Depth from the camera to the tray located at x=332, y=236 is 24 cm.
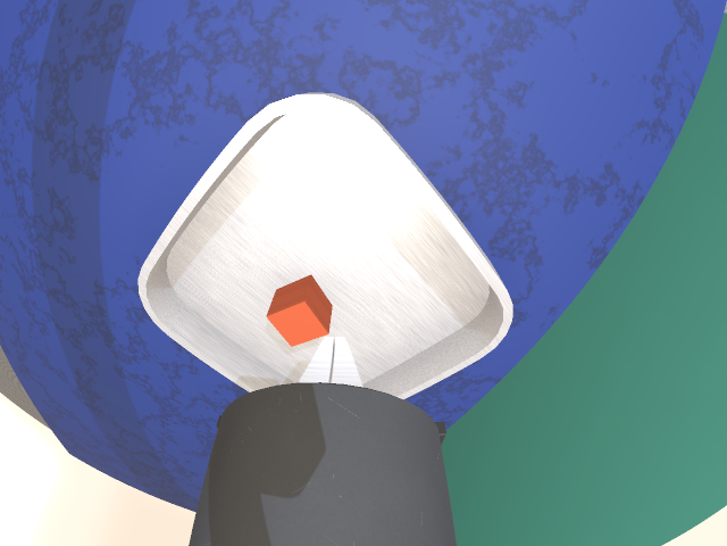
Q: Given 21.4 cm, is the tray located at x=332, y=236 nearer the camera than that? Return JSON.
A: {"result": false}
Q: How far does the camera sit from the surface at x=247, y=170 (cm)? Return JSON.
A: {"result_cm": 21.2}
